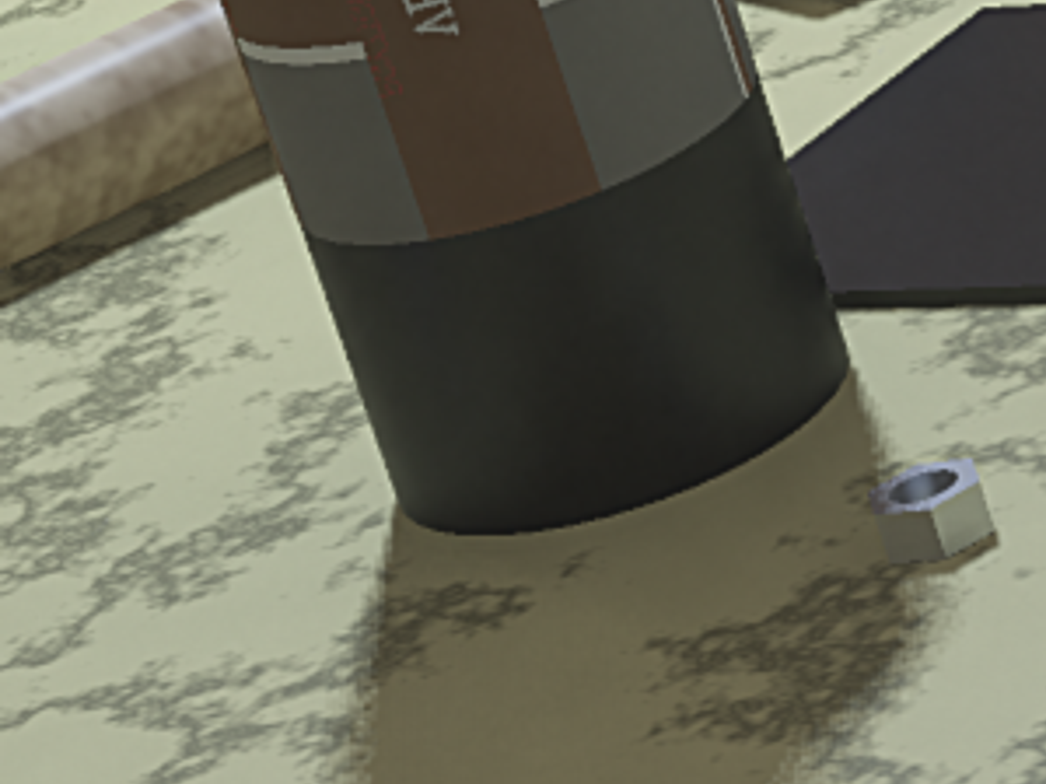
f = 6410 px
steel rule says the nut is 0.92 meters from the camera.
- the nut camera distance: 0.92 meters
